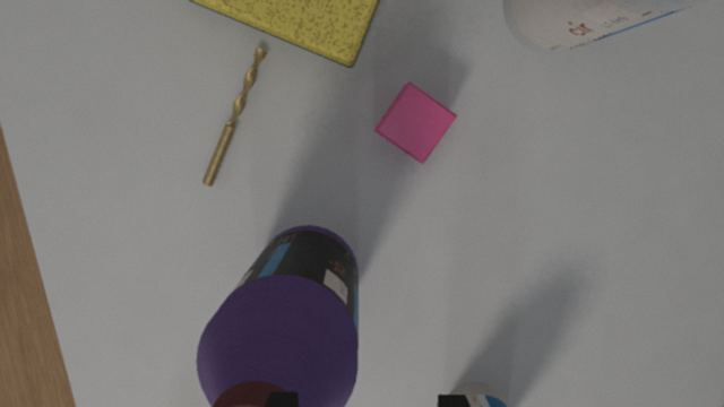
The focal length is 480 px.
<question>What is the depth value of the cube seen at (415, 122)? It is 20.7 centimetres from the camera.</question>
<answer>20.7 centimetres</answer>
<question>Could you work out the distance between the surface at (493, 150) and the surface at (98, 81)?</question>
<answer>19.2 centimetres</answer>
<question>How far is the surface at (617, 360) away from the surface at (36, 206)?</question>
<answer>30.7 centimetres</answer>
